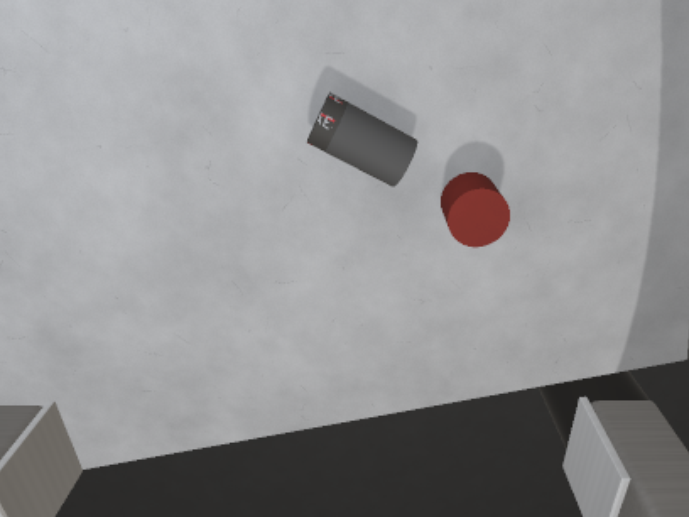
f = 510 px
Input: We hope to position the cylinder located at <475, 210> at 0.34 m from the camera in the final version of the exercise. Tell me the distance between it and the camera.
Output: About 0.319 m.
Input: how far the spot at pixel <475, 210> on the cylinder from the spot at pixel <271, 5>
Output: About 0.171 m.
